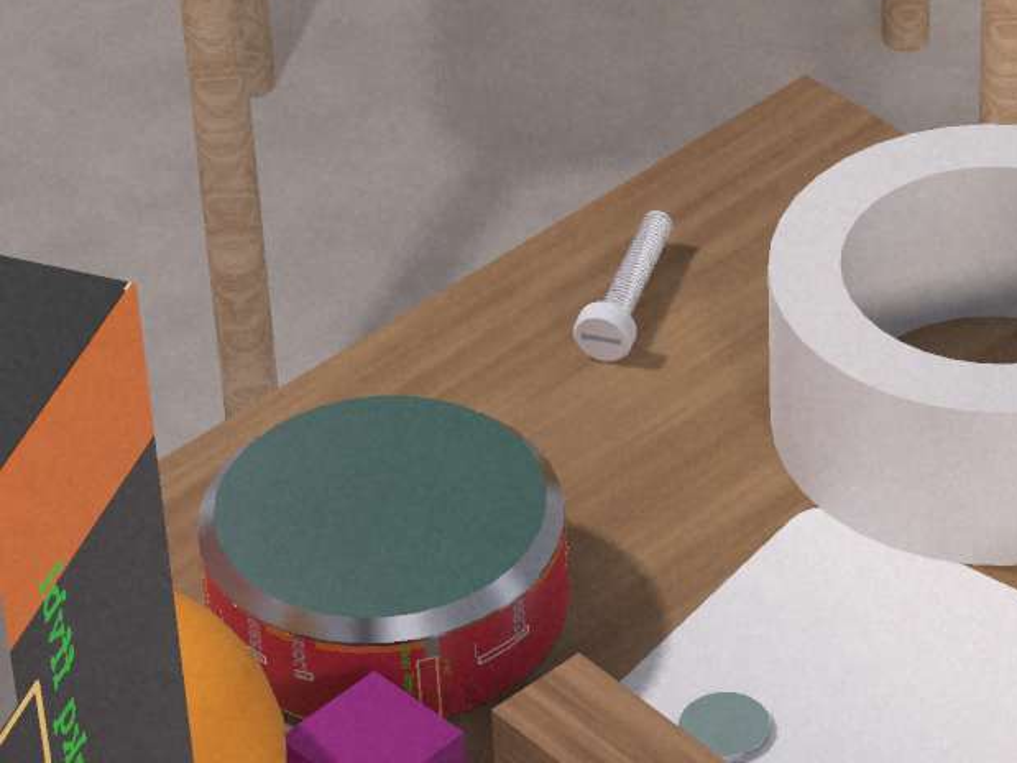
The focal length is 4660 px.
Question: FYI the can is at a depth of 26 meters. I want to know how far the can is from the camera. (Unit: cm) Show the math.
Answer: 26 meters can't be right, so I'll go by the picture.
Real size ≈ 8.4 cm
Endpoints: (201, 558), (567, 558)
Size in the image = 567 - 201 = 366 px
Distance = focal length × real size / size in the image = 4660 × 8.4 / 366 = 107.0 cm
